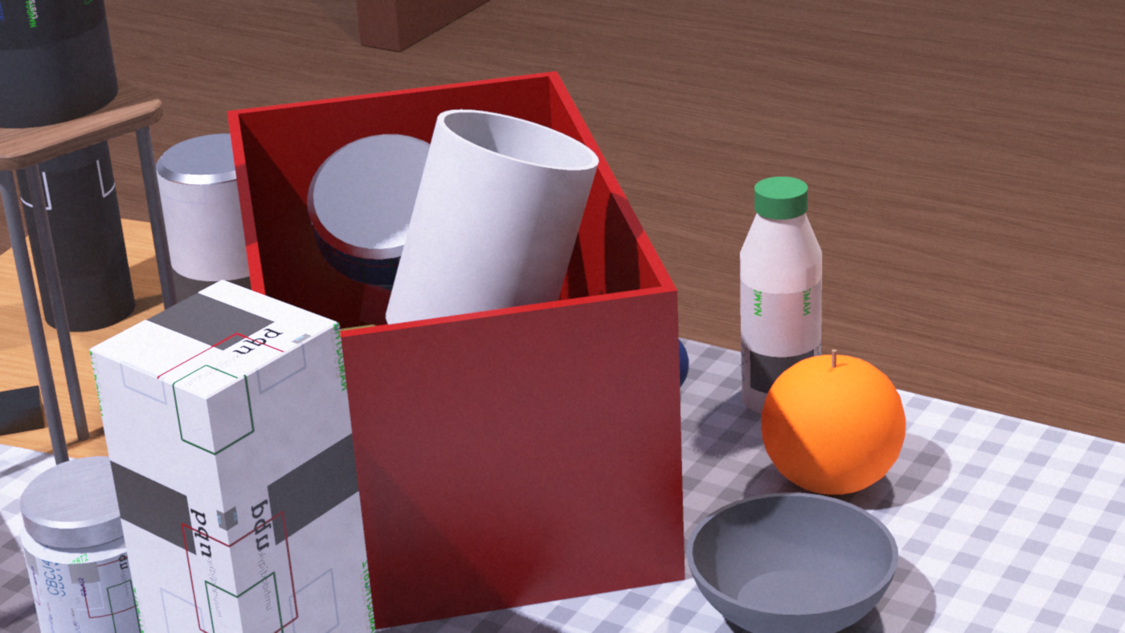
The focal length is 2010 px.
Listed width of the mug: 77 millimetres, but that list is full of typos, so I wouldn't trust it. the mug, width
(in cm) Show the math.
Distance ≈ 100.5 cm
Edge pixels: (413, 210), (571, 252)
Span in the image = √((571 − 413)² + (252 − 210)²) = 163 px
Actual span = distance × span in the image ÷ focal length = 100.5 × 163 ÷ 2010 = 8.2 cm
